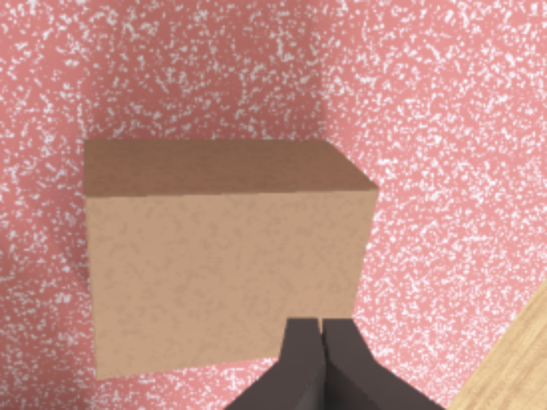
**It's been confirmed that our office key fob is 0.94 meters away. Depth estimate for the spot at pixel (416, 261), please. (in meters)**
0.282 meters

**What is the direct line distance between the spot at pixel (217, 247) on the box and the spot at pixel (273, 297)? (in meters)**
0.032 meters

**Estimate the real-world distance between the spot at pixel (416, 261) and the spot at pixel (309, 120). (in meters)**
0.102 meters

